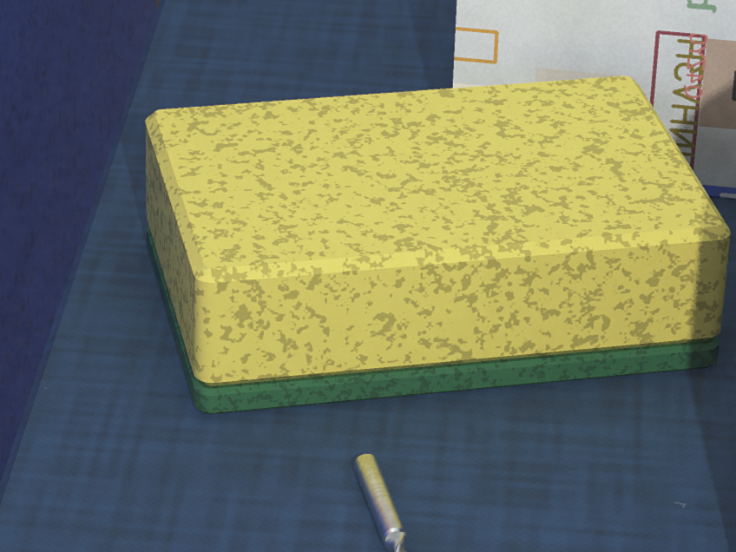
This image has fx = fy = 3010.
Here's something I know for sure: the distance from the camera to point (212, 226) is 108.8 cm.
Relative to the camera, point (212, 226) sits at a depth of 108.8 cm.
